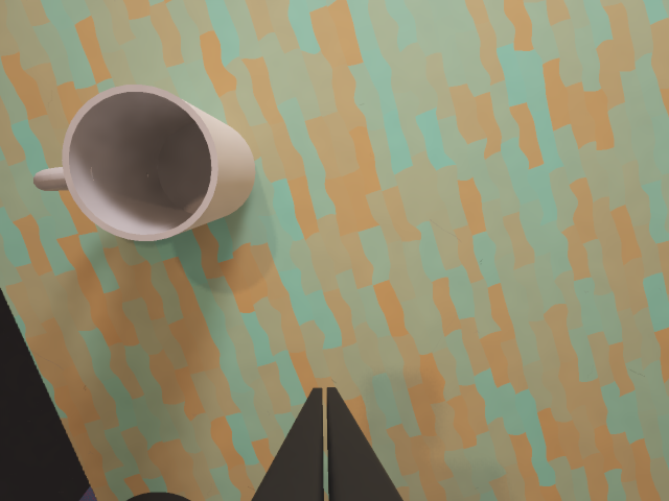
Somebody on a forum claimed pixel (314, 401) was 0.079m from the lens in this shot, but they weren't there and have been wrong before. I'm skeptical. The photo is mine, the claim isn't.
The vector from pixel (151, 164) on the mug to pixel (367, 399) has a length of 0.228m.
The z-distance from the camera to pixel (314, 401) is 0.101m.
